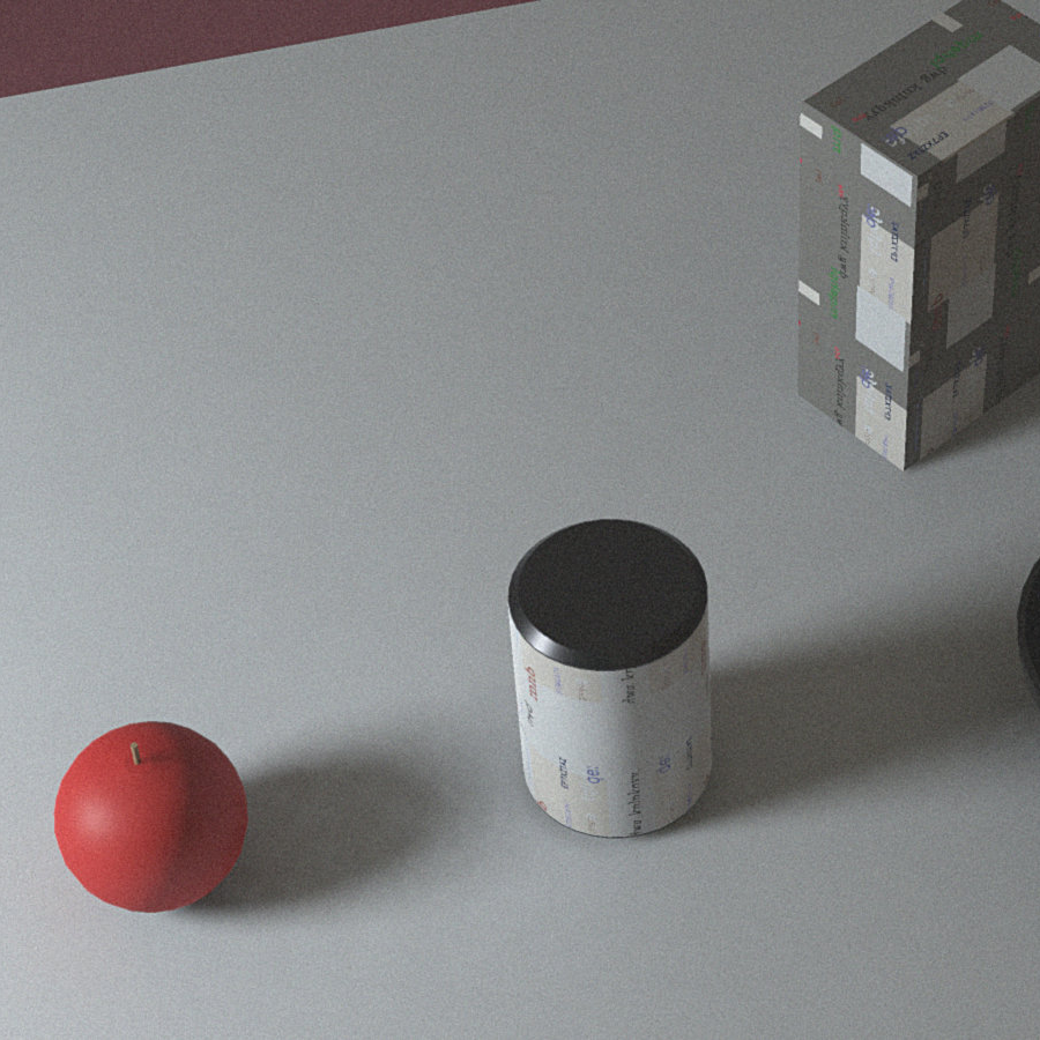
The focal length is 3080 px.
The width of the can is 72 mm.
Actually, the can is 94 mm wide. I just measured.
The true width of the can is 94 mm.
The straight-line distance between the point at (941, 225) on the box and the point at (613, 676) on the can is 320 mm.
